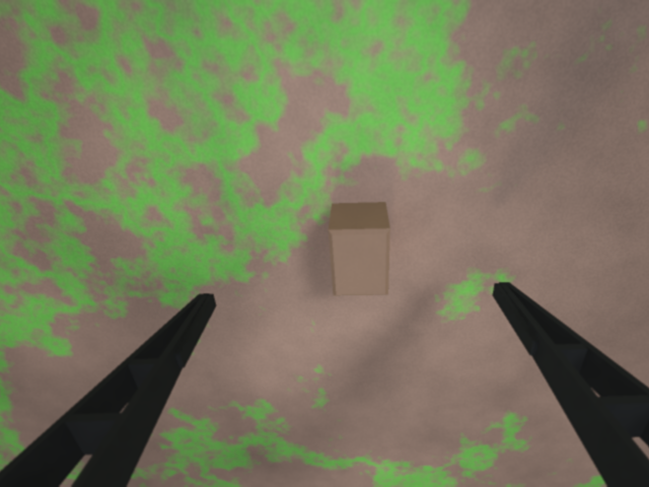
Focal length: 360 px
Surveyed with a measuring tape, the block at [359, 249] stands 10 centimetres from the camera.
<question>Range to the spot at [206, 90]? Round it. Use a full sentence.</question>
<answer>Seen from the camera, the spot at [206, 90] lies at a depth of 10 centimetres.</answer>
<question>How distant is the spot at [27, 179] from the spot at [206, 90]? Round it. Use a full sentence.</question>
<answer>The vector from the spot at [206, 90] to the spot at [27, 179] has a length of 7 centimetres.</answer>
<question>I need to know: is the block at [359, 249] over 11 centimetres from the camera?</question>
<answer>Nope</answer>
